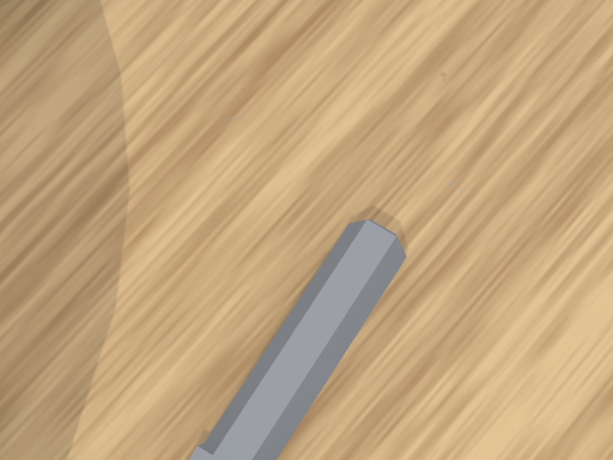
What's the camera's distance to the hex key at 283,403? Roughly 0.349 meters.
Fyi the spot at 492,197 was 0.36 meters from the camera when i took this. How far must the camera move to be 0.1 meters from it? 0.26 meters.
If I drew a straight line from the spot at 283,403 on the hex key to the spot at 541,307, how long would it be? Roughly 0.041 meters.
